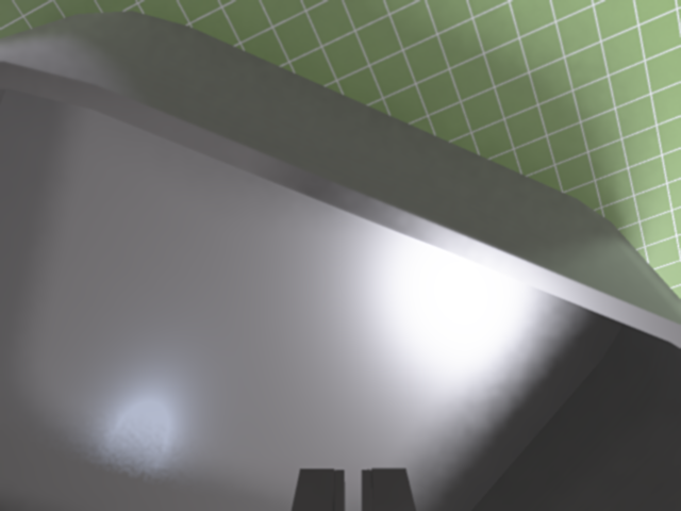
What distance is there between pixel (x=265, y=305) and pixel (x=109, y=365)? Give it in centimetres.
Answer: ~7 centimetres
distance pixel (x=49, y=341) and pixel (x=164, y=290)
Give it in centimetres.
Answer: ~5.3 centimetres
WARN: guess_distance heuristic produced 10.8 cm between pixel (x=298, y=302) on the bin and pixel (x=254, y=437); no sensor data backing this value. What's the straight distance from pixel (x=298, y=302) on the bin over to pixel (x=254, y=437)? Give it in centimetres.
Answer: ~7.2 centimetres
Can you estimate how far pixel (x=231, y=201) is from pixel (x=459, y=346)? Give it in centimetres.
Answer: ~10.1 centimetres
